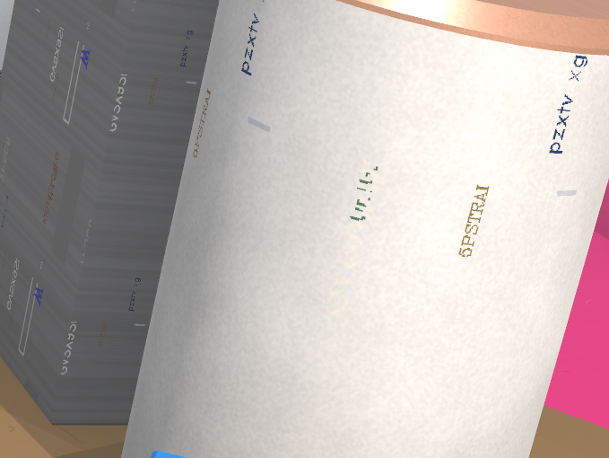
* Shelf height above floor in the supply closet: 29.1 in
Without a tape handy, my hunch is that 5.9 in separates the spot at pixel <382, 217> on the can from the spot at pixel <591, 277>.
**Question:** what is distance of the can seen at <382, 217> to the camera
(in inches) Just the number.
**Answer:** 11.5

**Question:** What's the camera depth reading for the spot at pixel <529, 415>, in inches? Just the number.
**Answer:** 12.6

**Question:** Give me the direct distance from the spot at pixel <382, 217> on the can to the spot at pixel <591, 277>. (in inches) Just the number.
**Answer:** 10.9

